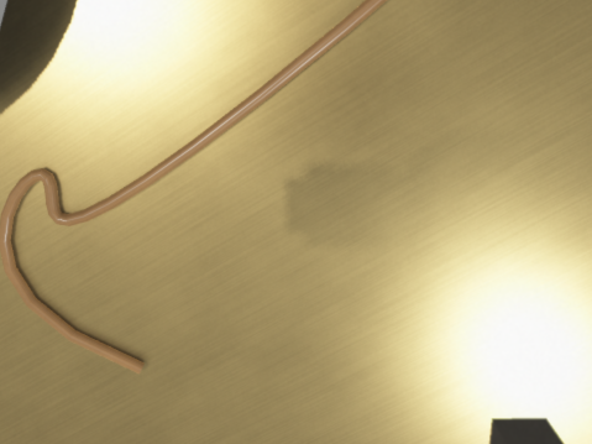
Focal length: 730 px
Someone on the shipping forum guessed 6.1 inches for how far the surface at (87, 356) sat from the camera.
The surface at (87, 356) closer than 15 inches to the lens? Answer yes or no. yes
